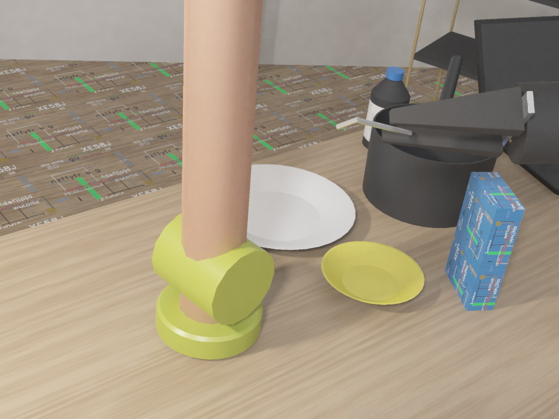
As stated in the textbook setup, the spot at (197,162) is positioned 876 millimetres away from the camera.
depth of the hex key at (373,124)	829 millimetres
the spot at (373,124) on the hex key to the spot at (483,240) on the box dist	322 millimetres
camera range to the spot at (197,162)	876 millimetres
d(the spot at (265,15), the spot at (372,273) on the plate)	2668 millimetres
